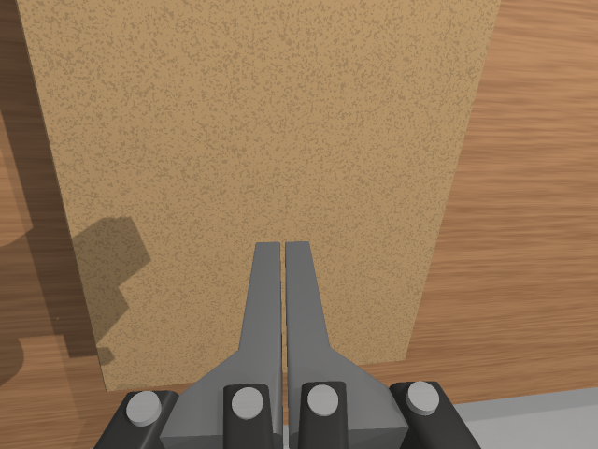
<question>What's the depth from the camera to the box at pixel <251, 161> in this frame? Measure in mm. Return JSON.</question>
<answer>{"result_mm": 158}</answer>
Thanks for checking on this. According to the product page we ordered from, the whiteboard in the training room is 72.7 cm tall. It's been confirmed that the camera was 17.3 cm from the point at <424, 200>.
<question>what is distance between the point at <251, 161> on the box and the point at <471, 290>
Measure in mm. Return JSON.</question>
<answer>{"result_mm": 195}</answer>
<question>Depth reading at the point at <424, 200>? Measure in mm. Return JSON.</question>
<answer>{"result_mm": 173}</answer>
